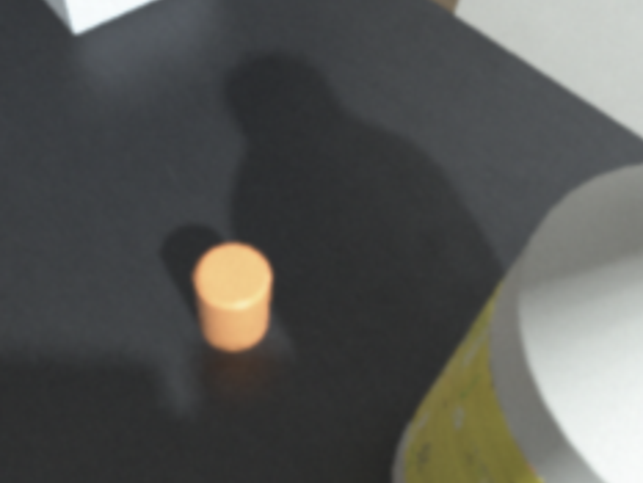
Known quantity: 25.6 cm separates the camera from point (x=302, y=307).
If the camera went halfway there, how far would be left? 12.8 cm
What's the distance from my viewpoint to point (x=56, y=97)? 29.8 cm
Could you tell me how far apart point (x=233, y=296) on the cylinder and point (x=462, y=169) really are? 12.5 cm
